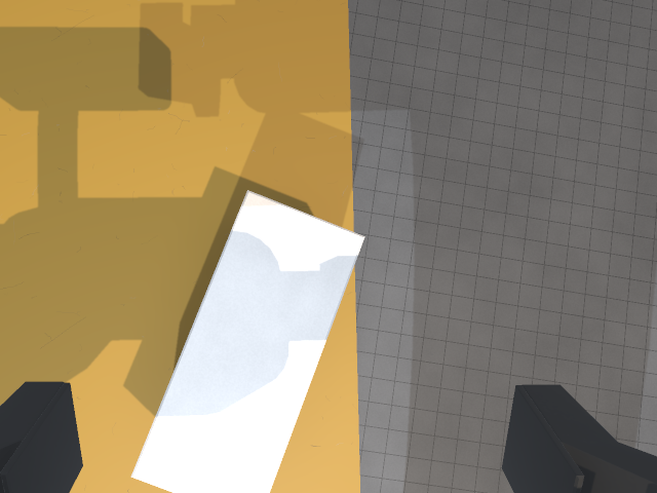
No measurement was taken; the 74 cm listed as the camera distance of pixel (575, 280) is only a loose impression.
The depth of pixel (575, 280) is 30.6 cm.
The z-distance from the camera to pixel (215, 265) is 27.9 cm.
